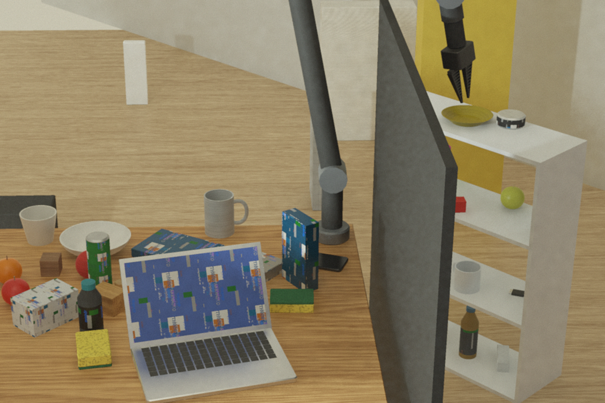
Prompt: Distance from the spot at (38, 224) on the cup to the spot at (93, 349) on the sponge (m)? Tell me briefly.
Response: approx 0.56 meters

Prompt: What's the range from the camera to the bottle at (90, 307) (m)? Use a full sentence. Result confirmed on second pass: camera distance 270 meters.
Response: I think there's been a mix-up: it looks like 2.58 meters, not 270 meters.

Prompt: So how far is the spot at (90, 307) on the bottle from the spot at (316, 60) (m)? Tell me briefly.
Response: The distance is about 0.77 meters.

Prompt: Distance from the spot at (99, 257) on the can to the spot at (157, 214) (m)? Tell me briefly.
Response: About 2.18 meters, straight-line.

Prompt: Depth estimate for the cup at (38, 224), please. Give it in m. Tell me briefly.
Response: About 2.96 meters from the camera.

